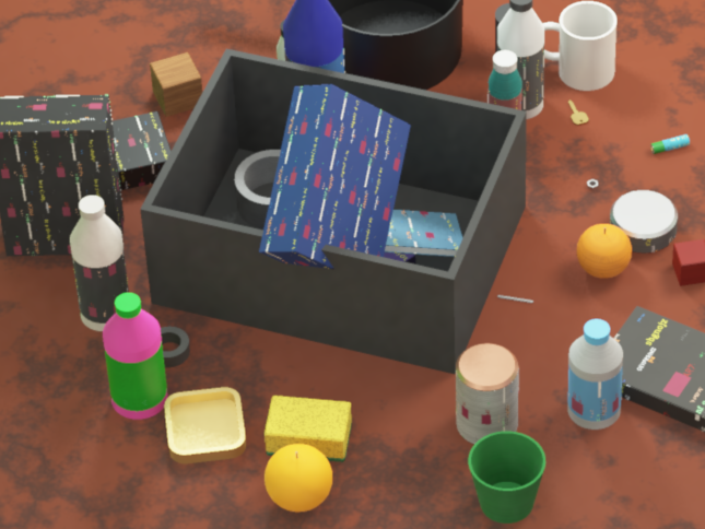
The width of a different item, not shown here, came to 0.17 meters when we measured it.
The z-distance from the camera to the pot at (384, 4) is 4.27 meters.
